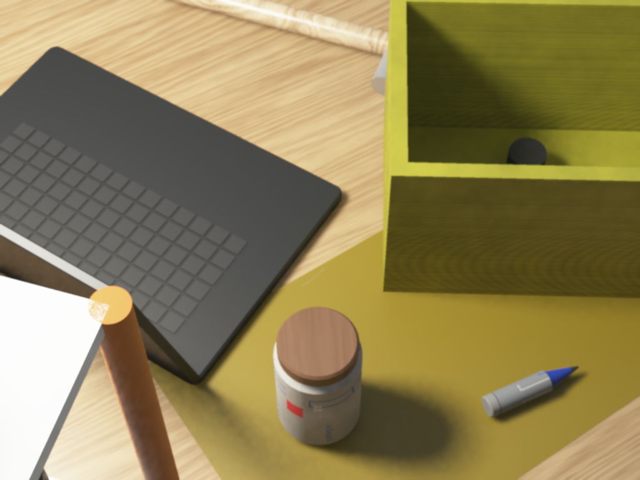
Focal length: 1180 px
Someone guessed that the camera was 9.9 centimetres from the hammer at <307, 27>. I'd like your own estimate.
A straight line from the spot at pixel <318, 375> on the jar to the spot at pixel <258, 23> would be 49.1 centimetres long.
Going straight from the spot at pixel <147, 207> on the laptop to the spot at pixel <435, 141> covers 28.2 centimetres.
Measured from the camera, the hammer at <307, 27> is 119.8 centimetres away.
